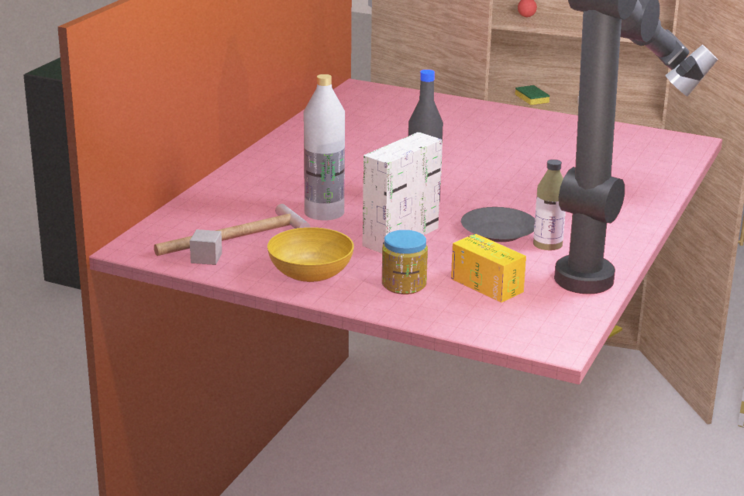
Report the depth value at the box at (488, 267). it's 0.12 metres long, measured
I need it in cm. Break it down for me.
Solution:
Real size ~ 12.0 cm, as given
Opposite edges: (452, 252), (524, 283)
Size in pixels = sqrt((524 - 452)**2 + (283 - 252)**2) = 78 px
Focal length ~ 1360 px
Depth = focal length * real size / size in pixels = 1360 * 12.0 / 78 = 209.2 cm
